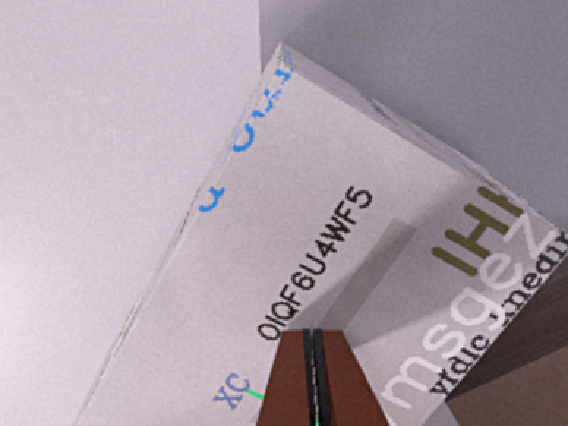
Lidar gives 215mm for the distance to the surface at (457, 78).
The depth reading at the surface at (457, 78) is 215mm.
